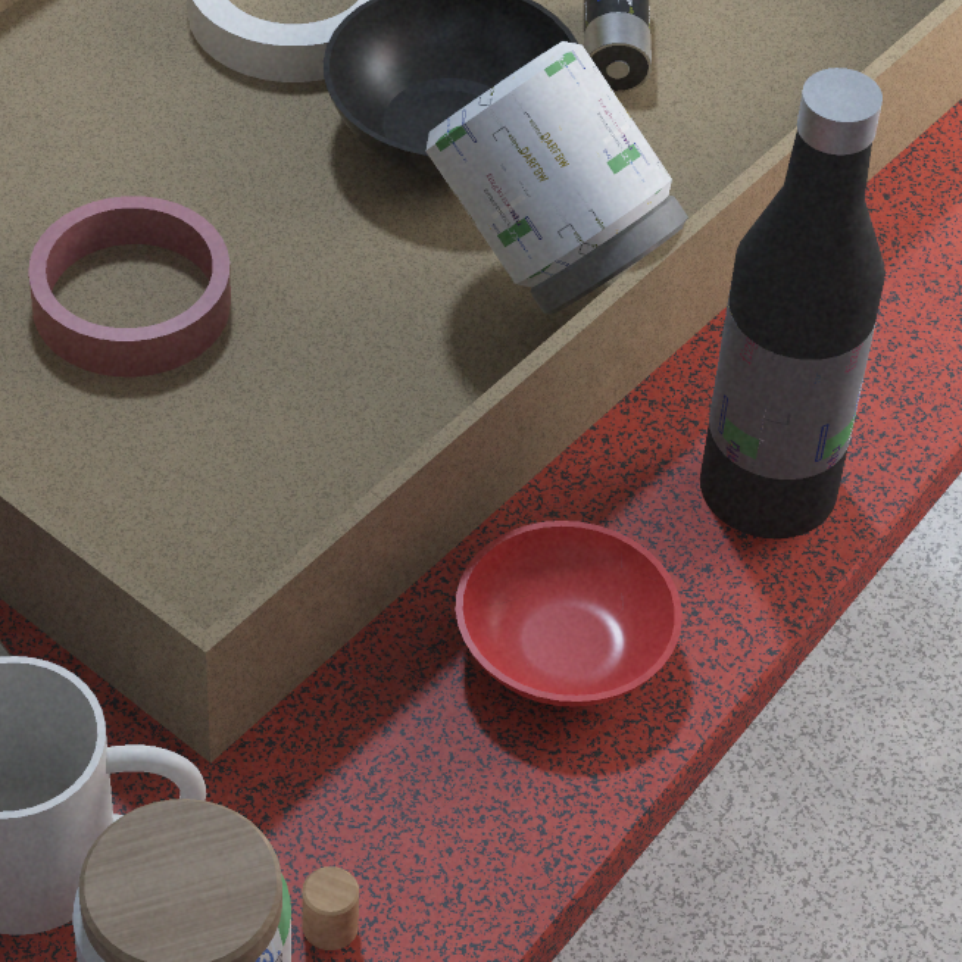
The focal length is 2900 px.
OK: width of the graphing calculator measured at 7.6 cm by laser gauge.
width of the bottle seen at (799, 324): 5.9 cm.
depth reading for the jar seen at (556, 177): 124.5 cm.
